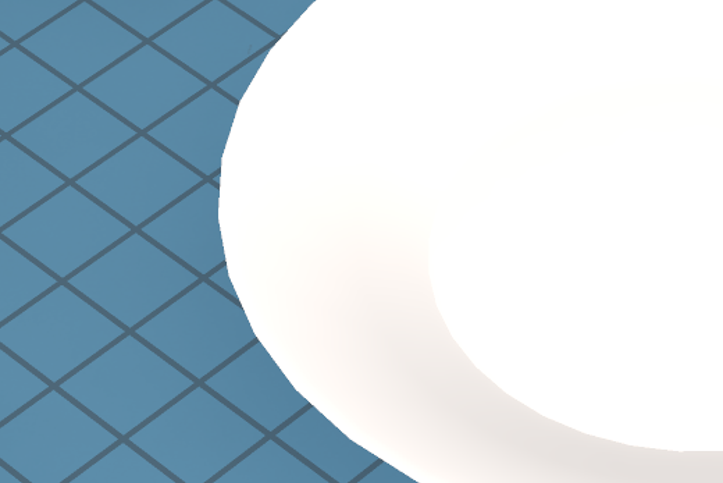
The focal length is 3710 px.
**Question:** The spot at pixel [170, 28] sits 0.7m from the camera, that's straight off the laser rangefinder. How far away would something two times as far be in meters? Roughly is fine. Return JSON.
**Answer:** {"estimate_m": 1.4}

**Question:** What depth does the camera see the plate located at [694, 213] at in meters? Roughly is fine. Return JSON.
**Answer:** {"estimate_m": 0.66}

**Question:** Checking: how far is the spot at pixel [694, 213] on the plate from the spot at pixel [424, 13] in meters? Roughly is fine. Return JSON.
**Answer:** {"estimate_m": 0.06}

